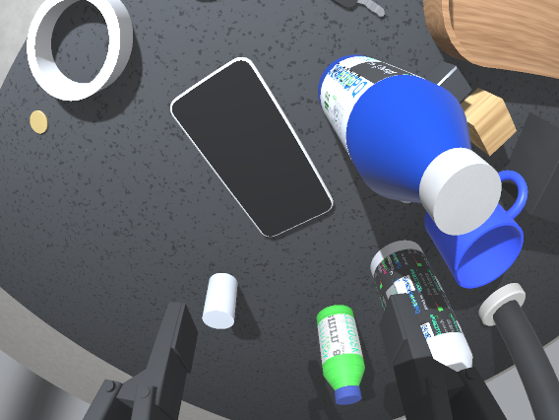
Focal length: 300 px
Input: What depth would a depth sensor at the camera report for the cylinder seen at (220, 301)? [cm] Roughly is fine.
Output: 31 centimetres
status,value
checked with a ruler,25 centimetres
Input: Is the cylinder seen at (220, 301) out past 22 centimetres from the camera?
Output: yes
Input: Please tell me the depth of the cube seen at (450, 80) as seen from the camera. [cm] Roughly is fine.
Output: 16 centimetres
